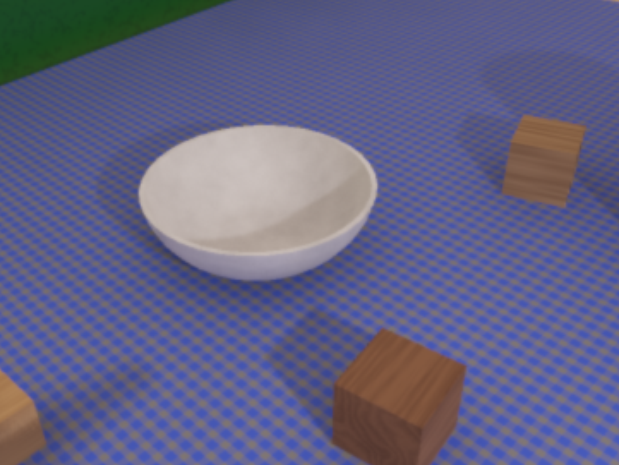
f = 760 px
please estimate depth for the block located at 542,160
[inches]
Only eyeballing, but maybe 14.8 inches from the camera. 18.7
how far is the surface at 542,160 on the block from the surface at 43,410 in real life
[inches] 12.6
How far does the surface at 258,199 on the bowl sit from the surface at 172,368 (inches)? 5.7
